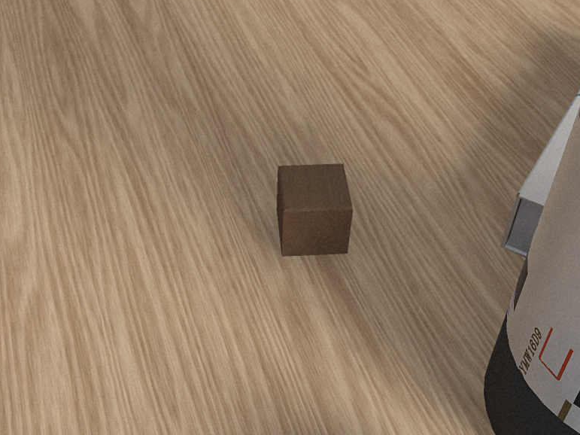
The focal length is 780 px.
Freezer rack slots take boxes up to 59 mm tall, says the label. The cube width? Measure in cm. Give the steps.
Distance from the camera ≈ 33.6 cm
Edge pixels: (277, 211), (352, 208)
Apparent size = √((352 − 277)² + (211 − 208)²) = 75 px
True size = distance from the camera × apparent size / focal length = 33.6 × 75 / 780 = 3.2 cm
